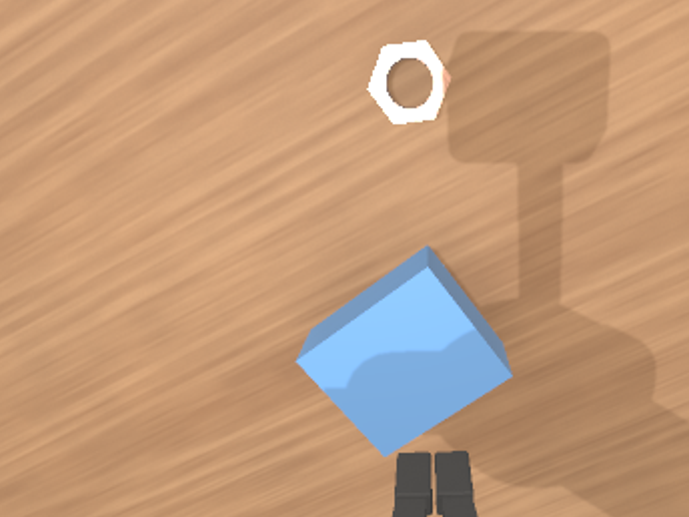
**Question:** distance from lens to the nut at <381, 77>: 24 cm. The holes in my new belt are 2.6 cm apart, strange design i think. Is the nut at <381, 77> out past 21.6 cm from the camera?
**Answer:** Yes.

